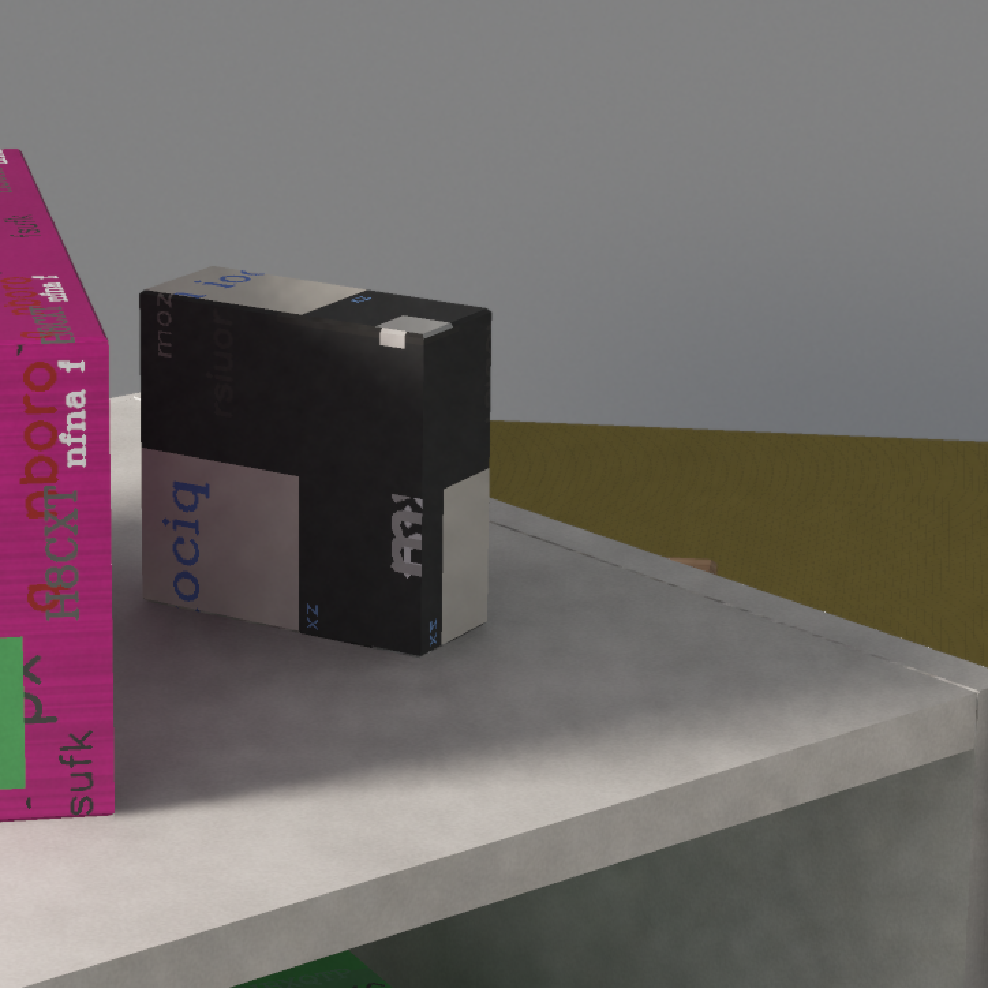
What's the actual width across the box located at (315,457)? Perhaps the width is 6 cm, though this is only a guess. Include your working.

Distance from the camera ≈ 86.5 cm
Edge pixels: (141, 459), (489, 464)
Apparent size = √((489 - 141)² + (464 - 459)²) = 348 px
Focal length ≈ 4000 px
Actual size = distance from the camera × apparent size / focal length = 86.5 × 348 / 4000 = 7.5 cm
